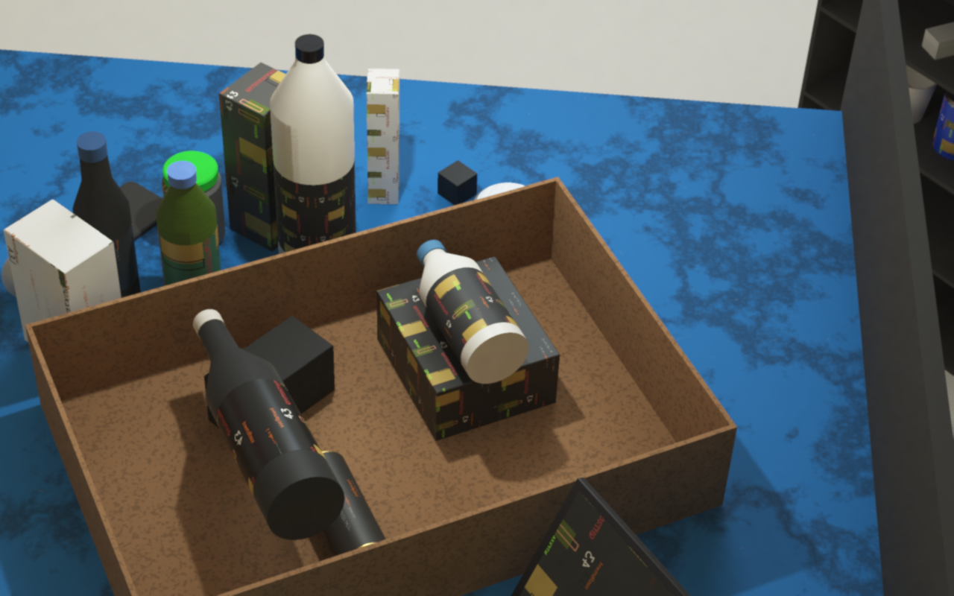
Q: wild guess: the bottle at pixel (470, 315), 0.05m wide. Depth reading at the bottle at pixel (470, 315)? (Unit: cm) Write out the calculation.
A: Real span: about 6.7 cm
Edge pixels: (439, 326), (494, 292)
Span in the image = sqrt((494 - 439)^2 + (326 - 292)^2) = 65 px
Focal length: about 1930 px
Depth = focal length * real span / span in the image = 1930 * 6.7 / 65 = 198.9 cm
